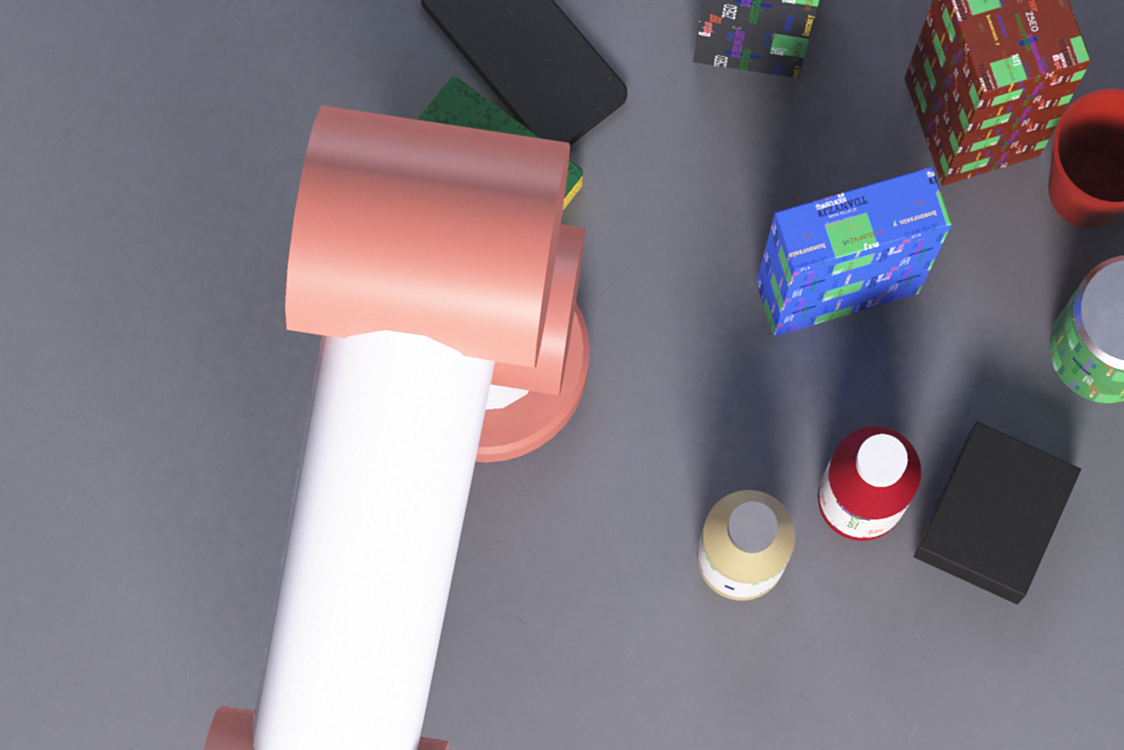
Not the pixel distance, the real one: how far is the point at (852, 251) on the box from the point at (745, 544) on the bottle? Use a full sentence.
From the point at (852, 251) on the box to the point at (745, 544) on the bottle it is 0.19 m.
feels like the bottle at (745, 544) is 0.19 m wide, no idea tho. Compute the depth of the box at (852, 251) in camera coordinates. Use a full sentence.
Measured from the camera, the box at (852, 251) is 2.03 m away.
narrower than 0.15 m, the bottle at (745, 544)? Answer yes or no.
Yes.
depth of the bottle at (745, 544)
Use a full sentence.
Relative to the camera, the bottle at (745, 544) sits at a depth of 2.05 m.
